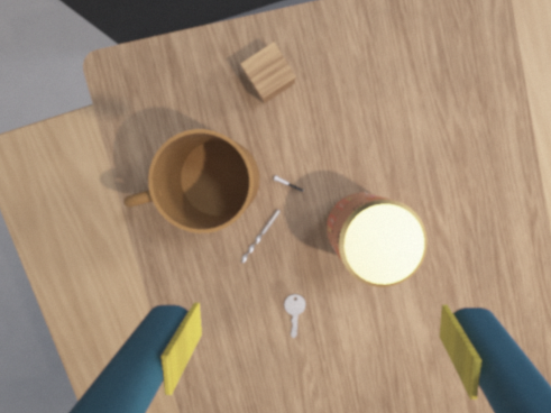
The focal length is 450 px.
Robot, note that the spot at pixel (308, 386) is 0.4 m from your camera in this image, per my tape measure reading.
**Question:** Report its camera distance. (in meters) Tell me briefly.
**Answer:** 0.4 m.

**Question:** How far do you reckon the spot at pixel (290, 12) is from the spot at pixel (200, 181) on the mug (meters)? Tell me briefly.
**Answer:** I get 0.16 m.

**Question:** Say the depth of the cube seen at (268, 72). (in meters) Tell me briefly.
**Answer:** 0.35 m from the camera.

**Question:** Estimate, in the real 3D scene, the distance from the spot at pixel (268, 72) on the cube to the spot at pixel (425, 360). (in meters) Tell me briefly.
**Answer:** It comes to 0.29 m.

